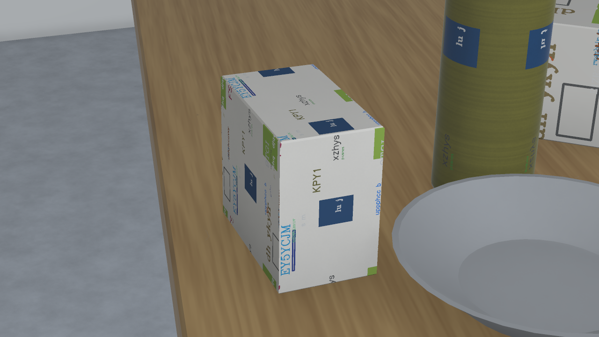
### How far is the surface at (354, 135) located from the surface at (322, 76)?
0.064 m

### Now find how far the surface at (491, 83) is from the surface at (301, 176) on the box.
0.118 m

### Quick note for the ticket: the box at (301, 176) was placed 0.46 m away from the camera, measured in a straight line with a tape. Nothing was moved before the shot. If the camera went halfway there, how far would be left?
0.23 m

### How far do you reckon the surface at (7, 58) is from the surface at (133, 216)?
0.971 m

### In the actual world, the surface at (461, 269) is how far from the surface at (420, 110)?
0.195 m

